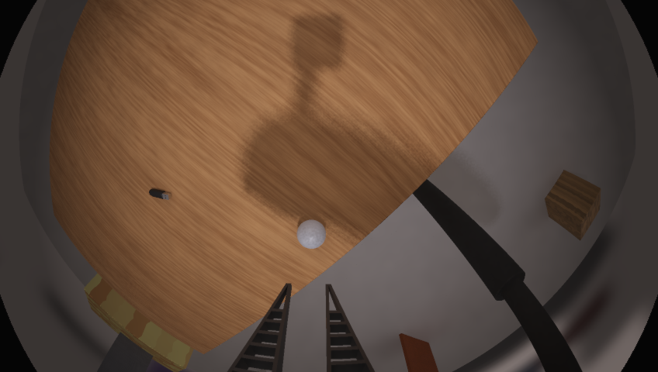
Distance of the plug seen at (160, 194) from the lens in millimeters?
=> Maybe 235 millimetres.
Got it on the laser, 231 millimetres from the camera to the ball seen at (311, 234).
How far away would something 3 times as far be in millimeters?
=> Going by the figure you gave, it's 693 millimetres.
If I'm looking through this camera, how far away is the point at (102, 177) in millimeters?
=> That's 234 millimetres.
